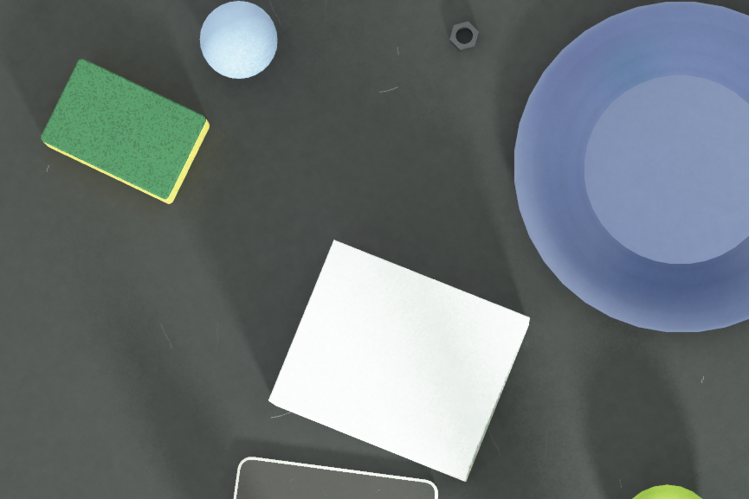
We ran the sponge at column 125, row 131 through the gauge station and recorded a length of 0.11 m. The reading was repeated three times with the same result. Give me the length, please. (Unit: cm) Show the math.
True span = 11.0 cm (as stated)
There's nothing to calculate: the length is 11.0 cm.
